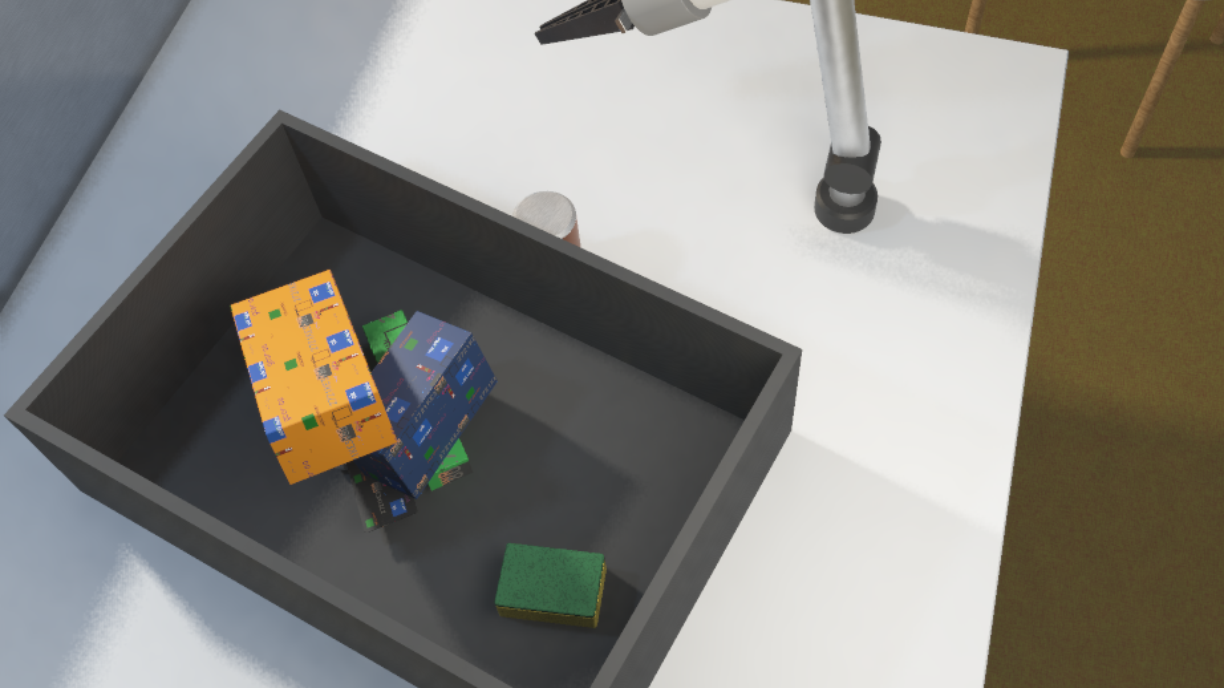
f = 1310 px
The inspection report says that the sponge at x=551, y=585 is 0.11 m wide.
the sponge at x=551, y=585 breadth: 0.11 m.
